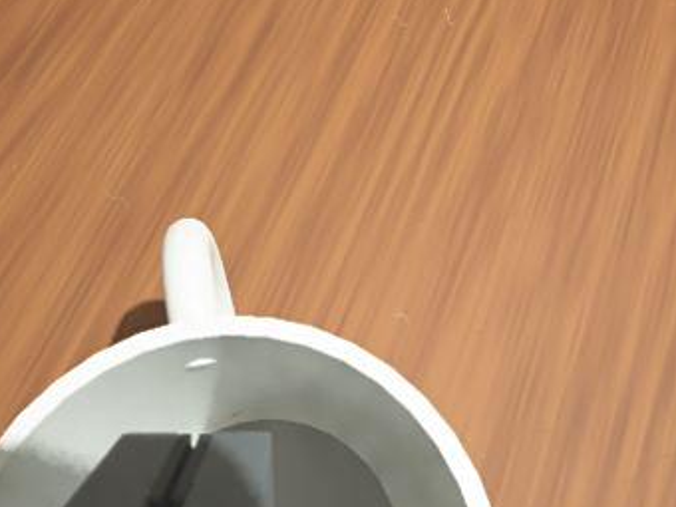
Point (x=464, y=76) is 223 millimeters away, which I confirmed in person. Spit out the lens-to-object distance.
223 millimeters.

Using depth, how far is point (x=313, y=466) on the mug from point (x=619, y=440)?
82 millimeters.

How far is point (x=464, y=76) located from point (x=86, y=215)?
126 millimeters.

